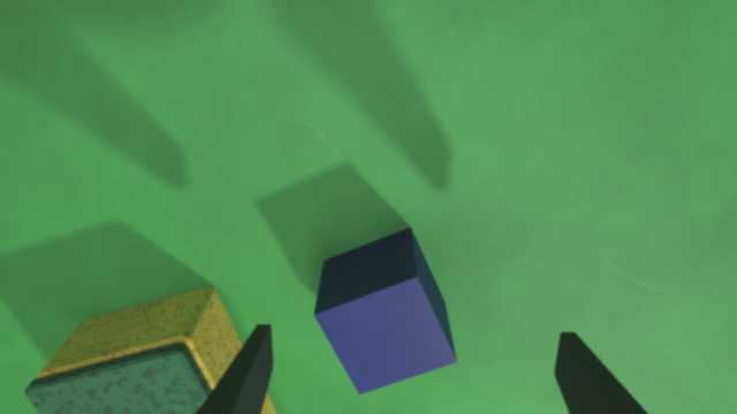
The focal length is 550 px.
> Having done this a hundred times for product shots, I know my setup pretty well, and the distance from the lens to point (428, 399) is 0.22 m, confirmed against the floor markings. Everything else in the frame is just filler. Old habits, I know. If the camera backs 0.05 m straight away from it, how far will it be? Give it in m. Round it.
0.27 m
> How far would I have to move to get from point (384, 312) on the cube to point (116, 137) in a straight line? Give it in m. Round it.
~0.1 m
